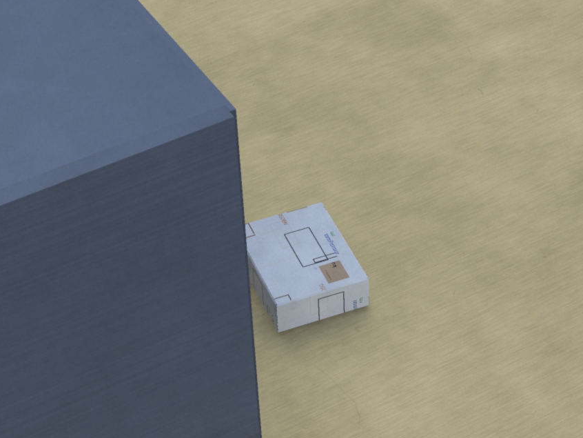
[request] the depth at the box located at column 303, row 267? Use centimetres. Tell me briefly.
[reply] It's about 100.1 cm away.
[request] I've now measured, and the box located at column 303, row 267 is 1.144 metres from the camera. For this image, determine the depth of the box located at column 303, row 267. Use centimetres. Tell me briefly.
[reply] The depth is 114.4 cm.
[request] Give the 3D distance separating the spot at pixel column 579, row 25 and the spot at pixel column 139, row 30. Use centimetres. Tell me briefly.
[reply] 52.6 cm
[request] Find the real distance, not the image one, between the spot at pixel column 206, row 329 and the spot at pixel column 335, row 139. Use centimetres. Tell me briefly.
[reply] It comes to 34.2 cm.
